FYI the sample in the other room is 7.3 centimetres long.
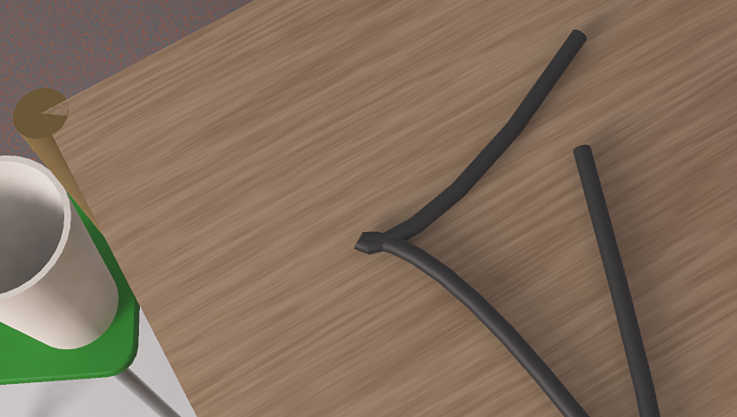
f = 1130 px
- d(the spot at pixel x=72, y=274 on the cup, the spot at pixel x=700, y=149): 29.3 centimetres
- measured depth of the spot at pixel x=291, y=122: 37.5 centimetres
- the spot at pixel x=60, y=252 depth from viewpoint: 49.6 centimetres
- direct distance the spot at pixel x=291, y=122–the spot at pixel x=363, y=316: 7.2 centimetres
